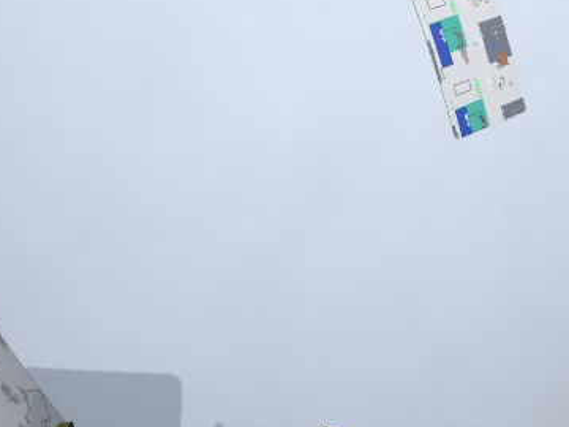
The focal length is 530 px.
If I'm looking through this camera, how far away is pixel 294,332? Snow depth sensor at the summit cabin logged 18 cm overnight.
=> 32.4 cm
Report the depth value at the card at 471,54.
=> 28.7 cm
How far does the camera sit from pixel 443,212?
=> 31.4 cm
